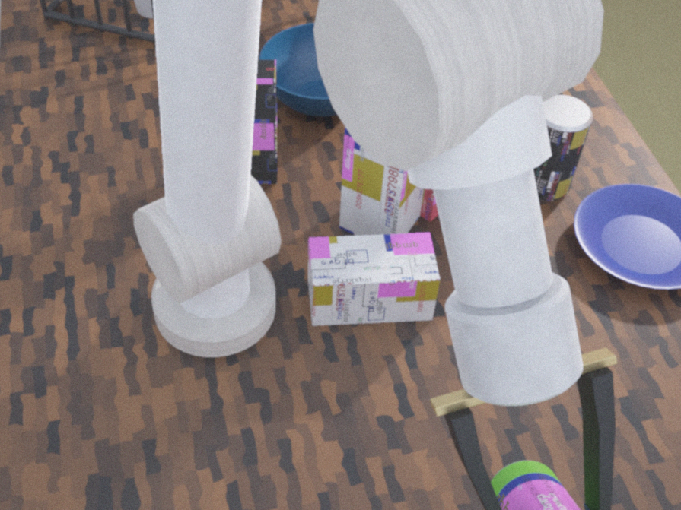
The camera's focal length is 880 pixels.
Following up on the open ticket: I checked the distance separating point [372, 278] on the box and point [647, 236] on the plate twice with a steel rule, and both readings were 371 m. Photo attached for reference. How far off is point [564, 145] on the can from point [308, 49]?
about 409 millimeters

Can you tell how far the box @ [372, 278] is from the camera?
about 930 millimeters

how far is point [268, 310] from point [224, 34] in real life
about 385 millimeters

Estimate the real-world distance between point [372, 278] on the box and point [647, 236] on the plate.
That 371 m doesn't fit this picture. I'd estimate 371 millimeters.

